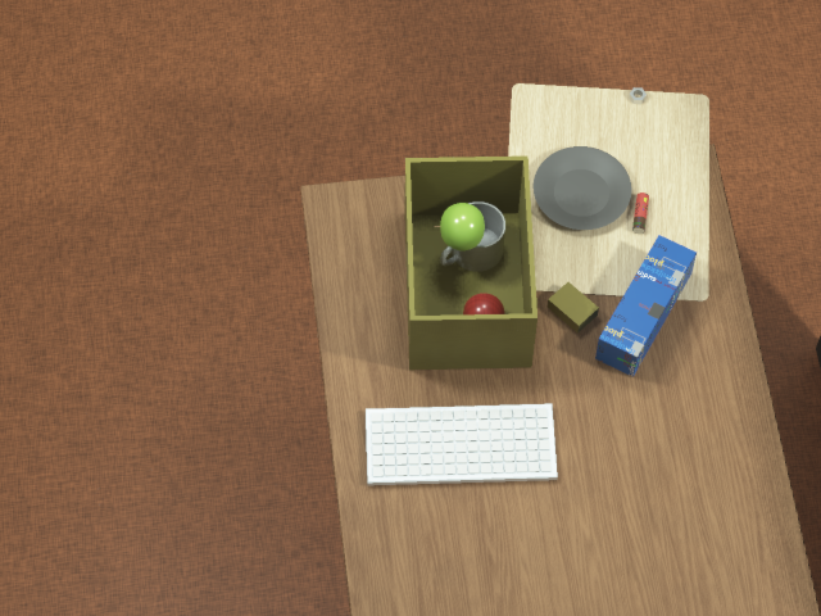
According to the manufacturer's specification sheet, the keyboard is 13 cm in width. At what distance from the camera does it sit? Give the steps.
Physical span = 13.0 cm (from the question)
Edges: (460, 407), (462, 482)
Apparent span = √((462 − 460)² + (482 − 407)²) = 75 px
Focal length ≈ 2200 px
Distance = focal length × physical span ÷ apparent span = 2200 × 13.0 ÷ 75 = 381.3 cm
